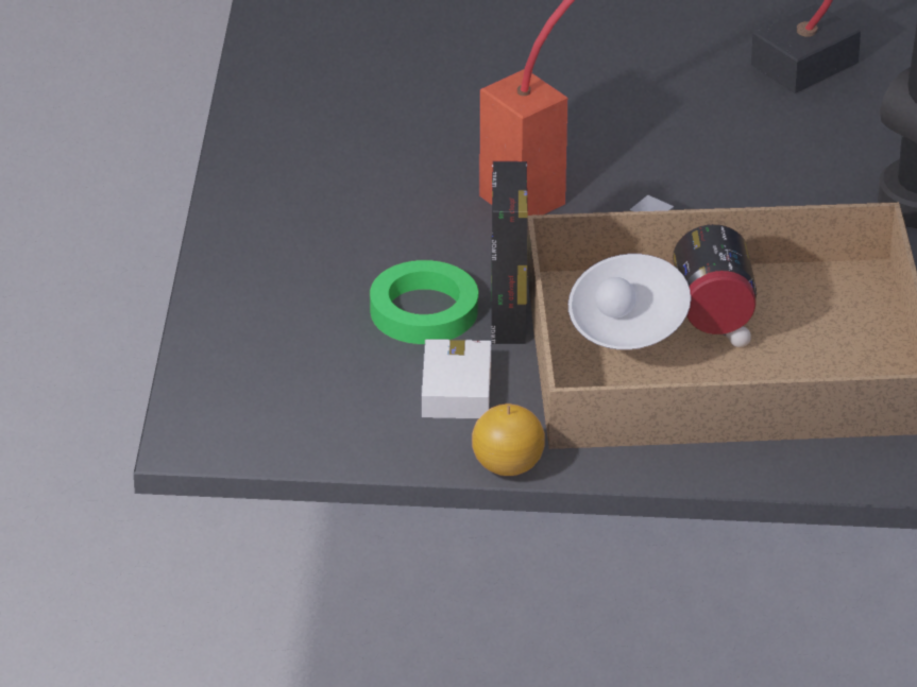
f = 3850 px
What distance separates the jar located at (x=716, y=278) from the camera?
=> about 3.98 m
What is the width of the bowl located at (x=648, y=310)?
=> about 0.13 m
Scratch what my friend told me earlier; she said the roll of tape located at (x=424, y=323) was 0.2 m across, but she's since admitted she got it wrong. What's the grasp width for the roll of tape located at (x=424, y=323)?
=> about 0.11 m
